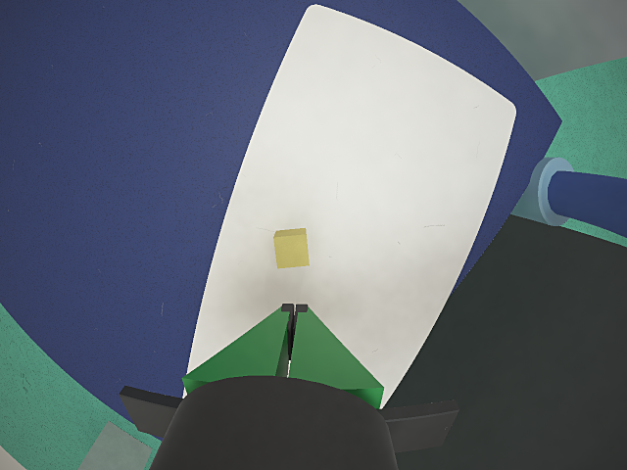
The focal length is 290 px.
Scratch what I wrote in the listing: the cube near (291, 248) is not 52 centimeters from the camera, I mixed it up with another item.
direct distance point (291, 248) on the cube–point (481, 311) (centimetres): 59.4
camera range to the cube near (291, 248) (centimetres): 26.5
